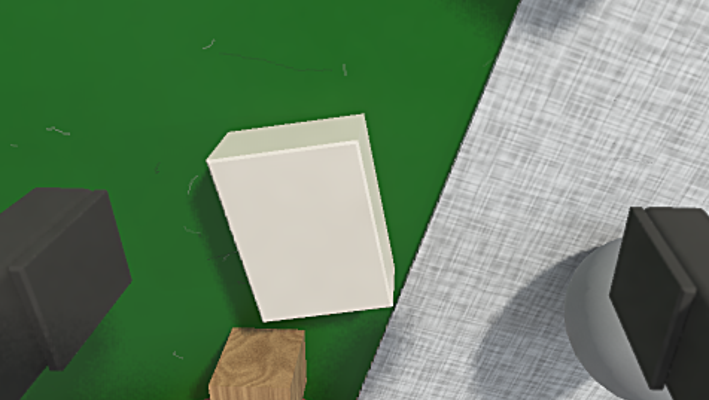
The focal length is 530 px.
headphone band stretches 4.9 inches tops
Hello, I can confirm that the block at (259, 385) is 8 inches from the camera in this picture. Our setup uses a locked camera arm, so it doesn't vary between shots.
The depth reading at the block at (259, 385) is 8 inches.
